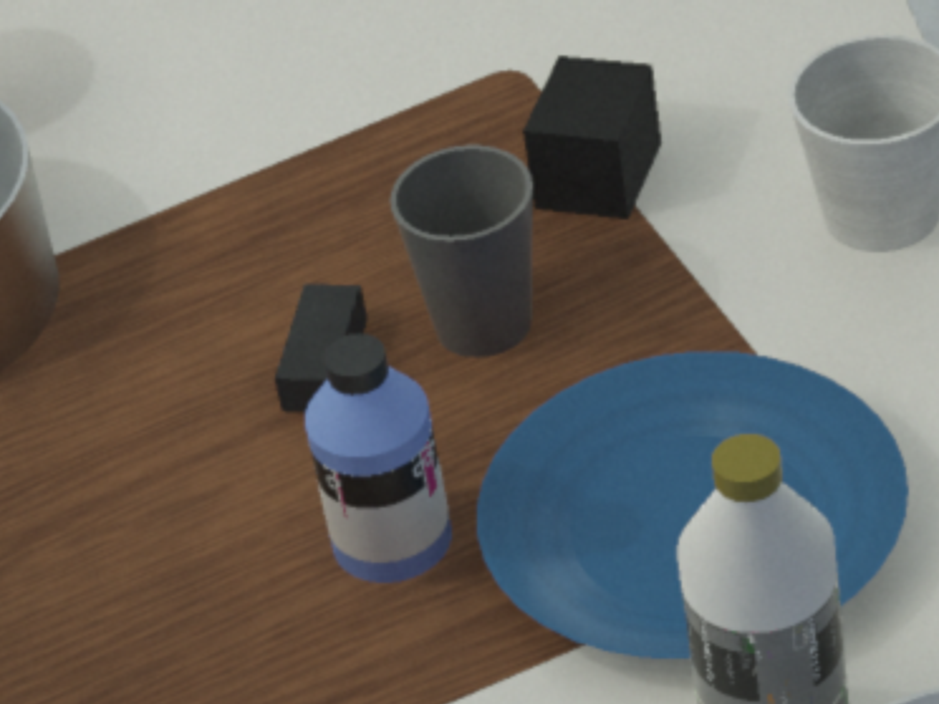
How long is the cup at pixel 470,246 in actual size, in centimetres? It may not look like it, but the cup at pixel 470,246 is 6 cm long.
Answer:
6 cm
